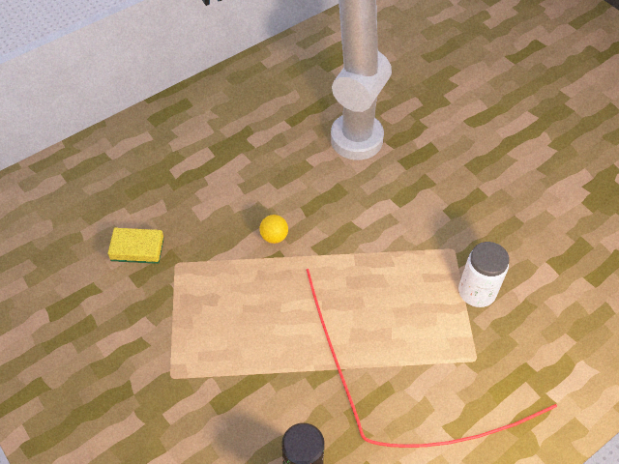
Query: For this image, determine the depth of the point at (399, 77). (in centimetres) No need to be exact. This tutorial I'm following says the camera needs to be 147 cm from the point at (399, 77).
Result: 178 cm.
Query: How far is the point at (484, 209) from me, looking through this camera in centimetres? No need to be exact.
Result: 157 cm.
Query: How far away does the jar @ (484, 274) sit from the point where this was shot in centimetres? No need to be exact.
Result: 134 cm.
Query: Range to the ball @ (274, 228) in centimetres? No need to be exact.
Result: 147 cm.
